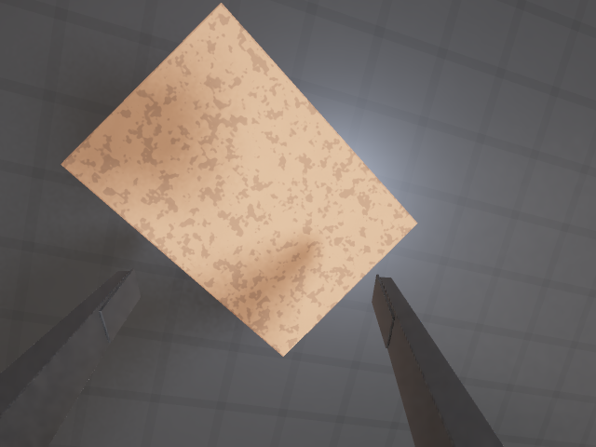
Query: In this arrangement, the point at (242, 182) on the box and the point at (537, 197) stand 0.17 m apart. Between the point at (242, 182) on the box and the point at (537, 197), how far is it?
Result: 0.17 m
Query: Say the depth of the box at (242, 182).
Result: ~0.143 m
